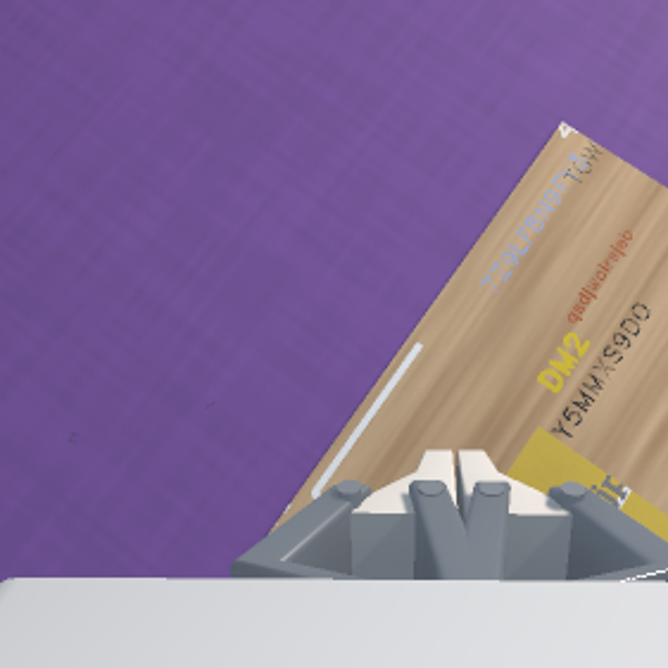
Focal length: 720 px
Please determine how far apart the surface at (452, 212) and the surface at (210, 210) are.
It comes to 62 millimeters.

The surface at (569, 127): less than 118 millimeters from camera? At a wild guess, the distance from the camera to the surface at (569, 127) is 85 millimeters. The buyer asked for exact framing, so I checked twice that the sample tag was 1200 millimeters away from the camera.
Nope

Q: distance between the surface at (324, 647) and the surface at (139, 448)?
I'd say 100 millimeters.

